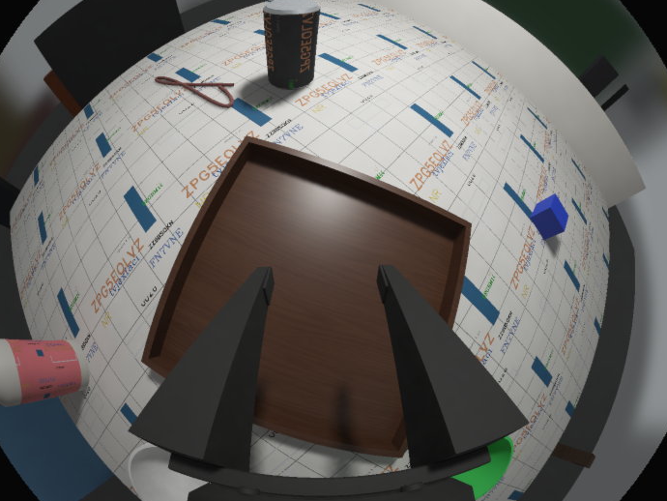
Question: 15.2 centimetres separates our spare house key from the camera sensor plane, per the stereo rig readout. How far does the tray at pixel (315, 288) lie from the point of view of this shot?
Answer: 20.8 centimetres

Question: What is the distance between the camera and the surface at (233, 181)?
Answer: 22.1 centimetres

